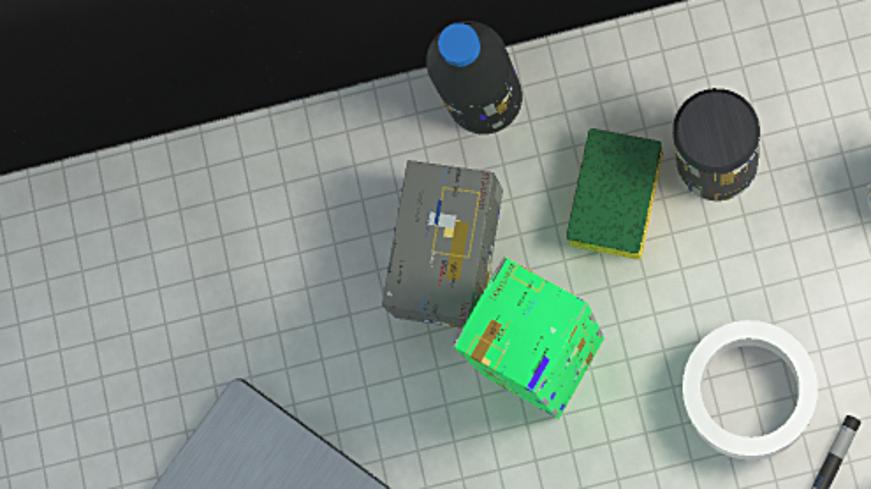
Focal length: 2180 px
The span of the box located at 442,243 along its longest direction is 0.12 m.
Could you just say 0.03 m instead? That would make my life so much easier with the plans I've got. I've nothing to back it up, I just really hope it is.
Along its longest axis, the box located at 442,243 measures 0.12 m.
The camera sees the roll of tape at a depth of 1.68 m.
